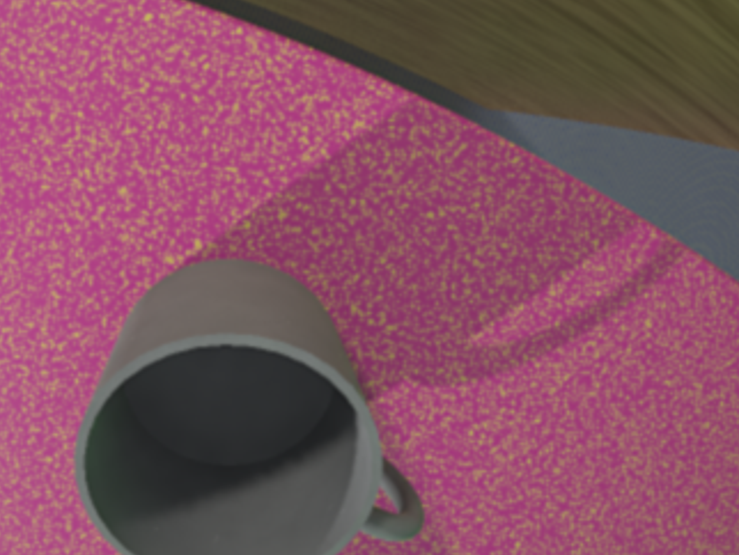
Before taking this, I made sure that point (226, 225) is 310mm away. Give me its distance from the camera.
Depth: 310mm.
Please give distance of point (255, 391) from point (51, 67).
Straight line: 192mm.
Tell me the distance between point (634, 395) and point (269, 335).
264mm
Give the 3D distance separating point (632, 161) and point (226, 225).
I get 1507mm.
